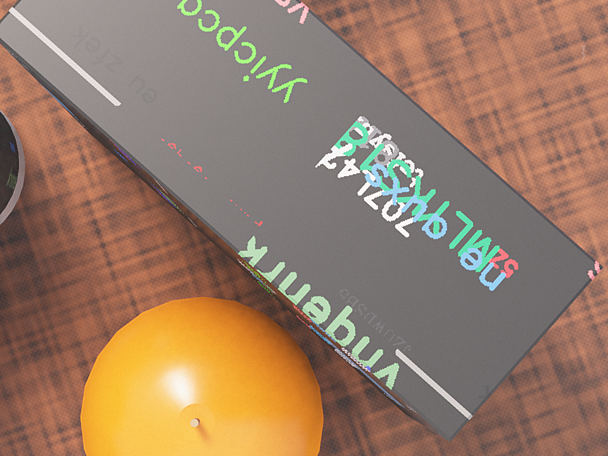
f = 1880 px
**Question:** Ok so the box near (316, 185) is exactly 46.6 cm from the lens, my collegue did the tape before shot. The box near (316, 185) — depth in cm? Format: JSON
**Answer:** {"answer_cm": 46.6}

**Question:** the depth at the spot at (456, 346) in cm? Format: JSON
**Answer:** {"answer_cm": 46.3}

